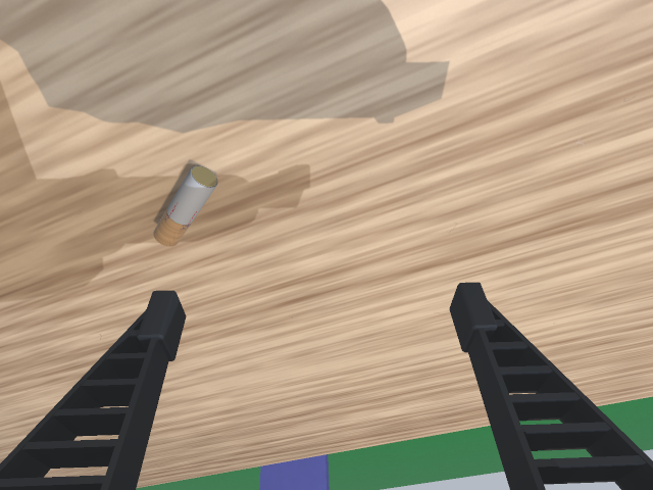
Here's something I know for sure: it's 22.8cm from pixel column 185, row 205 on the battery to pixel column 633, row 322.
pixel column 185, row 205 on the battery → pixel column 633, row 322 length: 22.8cm
